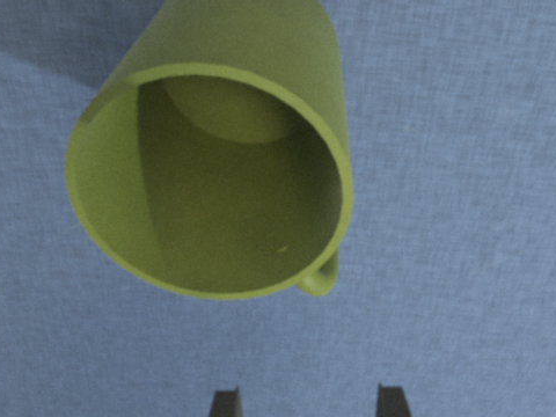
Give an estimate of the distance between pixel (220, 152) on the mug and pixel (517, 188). It comes to 15 cm.
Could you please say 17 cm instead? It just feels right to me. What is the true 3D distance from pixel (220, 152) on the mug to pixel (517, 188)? Estimated: 15 cm.
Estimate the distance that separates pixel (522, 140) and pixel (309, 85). It's about 15 cm.
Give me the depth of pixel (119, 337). 36 cm, roughly.
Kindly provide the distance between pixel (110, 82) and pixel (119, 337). ~25 cm
